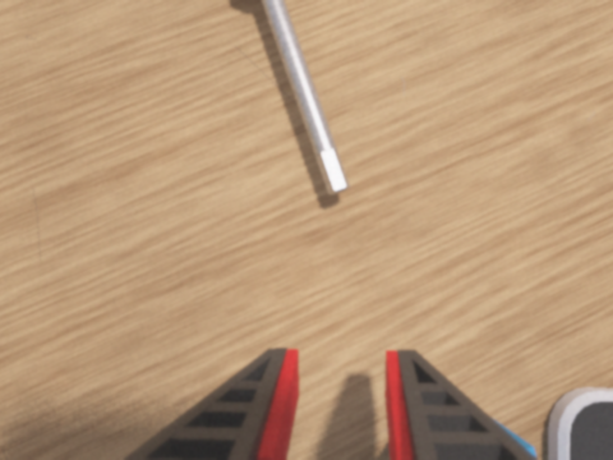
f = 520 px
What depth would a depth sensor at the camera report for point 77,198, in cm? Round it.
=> Around 13 centimeters
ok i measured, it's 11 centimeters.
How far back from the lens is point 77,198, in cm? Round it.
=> 11 centimeters
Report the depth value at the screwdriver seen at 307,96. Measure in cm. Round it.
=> Around 10 centimeters
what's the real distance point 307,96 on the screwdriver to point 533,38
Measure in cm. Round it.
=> Around 5 centimeters
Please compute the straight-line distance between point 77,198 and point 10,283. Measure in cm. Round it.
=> Around 2 centimeters
